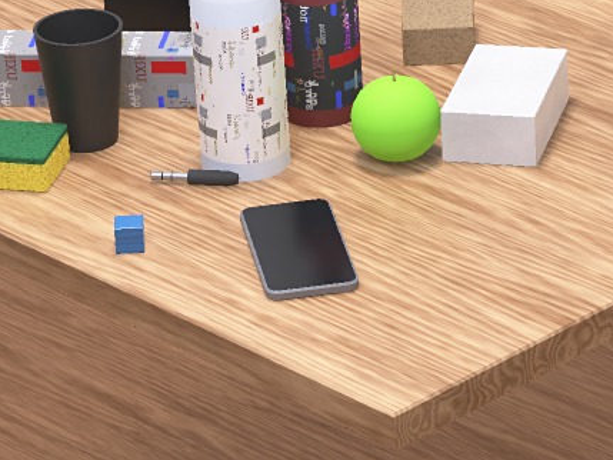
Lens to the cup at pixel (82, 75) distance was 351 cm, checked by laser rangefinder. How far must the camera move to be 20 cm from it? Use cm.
331 cm
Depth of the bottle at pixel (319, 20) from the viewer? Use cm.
352 cm
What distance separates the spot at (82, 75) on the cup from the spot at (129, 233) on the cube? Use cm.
18 cm
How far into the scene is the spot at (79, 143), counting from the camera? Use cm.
354 cm
